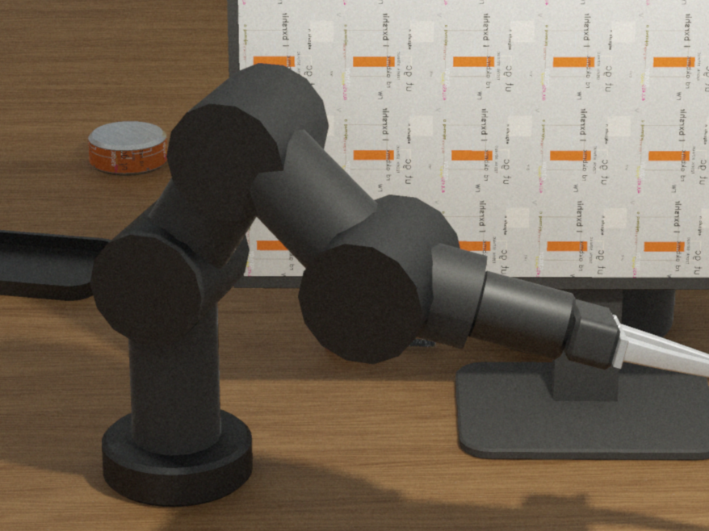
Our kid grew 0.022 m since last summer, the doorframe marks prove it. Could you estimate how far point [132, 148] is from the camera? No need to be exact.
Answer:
About 2.6 m from the camera.
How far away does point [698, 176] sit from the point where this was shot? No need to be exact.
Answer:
Roughly 2 m from the viewpoint.
